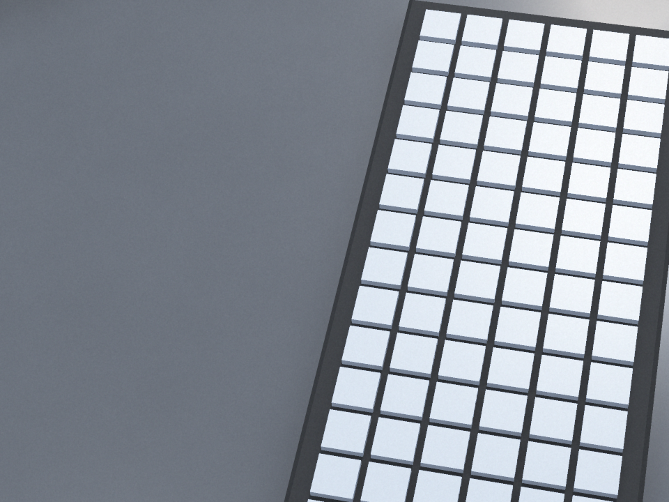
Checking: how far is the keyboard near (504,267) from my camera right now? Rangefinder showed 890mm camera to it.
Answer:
890mm
